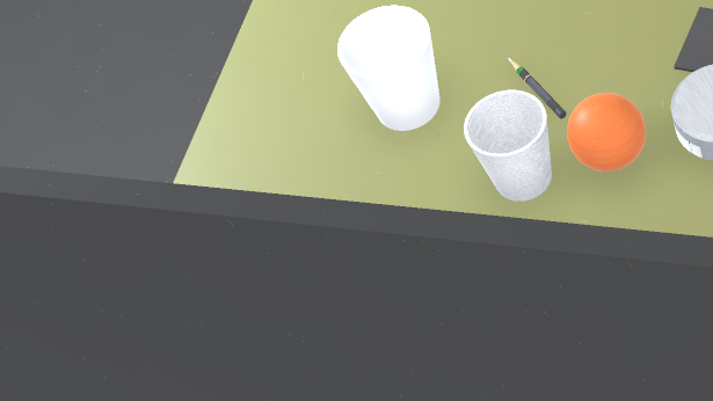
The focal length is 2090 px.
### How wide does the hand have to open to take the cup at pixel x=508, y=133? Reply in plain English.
About 6 centimetres across.

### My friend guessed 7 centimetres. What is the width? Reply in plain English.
It measures about 6 centimetres.

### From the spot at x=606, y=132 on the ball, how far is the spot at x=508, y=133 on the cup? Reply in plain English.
That's roughly 10 centimetres.

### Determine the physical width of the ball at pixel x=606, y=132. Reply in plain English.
It measures about 6 centimetres.

